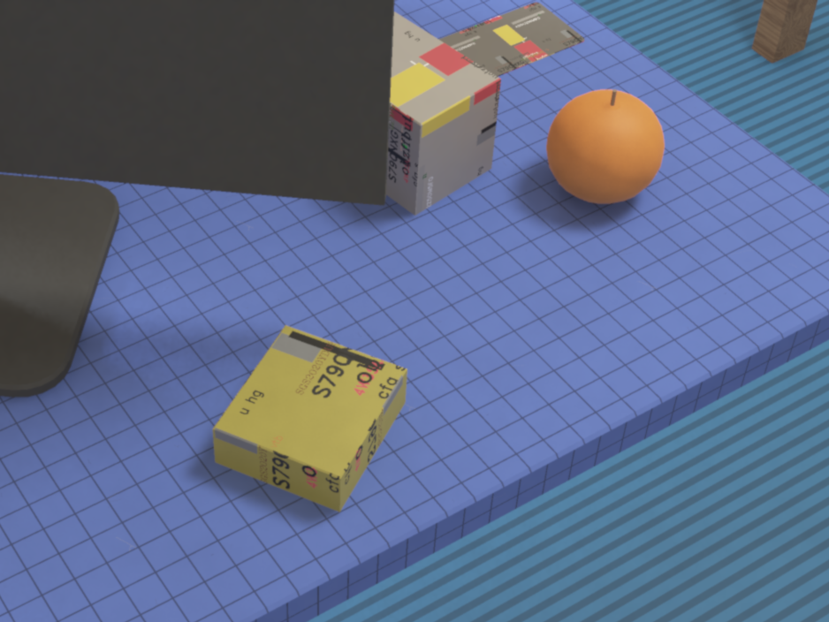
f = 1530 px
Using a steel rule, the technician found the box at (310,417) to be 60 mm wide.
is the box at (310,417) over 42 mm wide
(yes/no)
yes
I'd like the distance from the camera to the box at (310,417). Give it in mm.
602 mm
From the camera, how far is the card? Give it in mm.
808 mm
